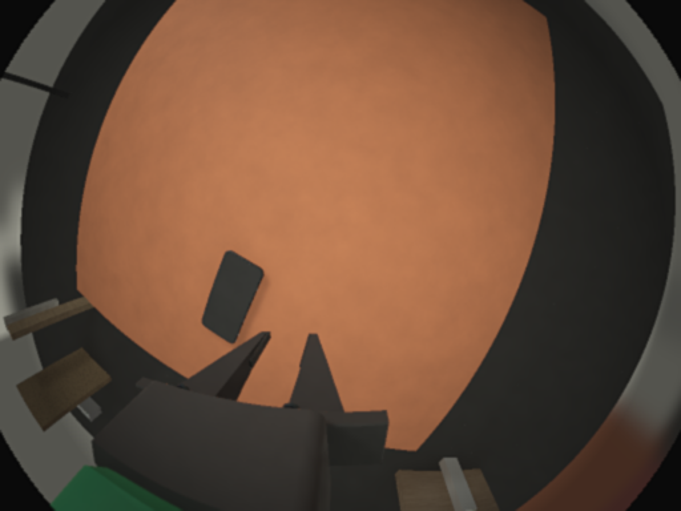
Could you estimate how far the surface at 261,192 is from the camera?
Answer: 324 mm
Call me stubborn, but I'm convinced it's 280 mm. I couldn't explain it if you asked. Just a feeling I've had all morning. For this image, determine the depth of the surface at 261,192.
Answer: 324 mm
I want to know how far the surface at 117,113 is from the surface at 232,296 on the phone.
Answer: 528 mm
